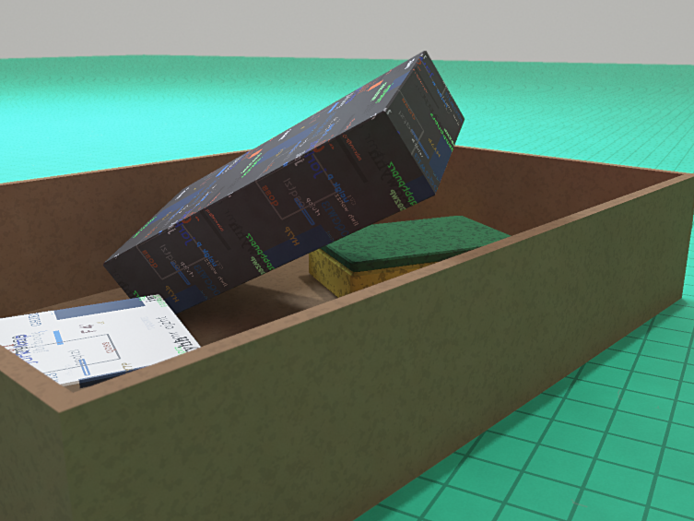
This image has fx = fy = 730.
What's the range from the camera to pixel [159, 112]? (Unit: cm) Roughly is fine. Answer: 149
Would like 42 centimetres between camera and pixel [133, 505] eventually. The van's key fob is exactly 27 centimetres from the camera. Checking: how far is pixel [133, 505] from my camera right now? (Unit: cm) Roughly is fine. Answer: 17
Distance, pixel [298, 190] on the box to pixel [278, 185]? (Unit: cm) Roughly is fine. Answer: 1
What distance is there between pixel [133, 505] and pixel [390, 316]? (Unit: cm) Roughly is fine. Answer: 9
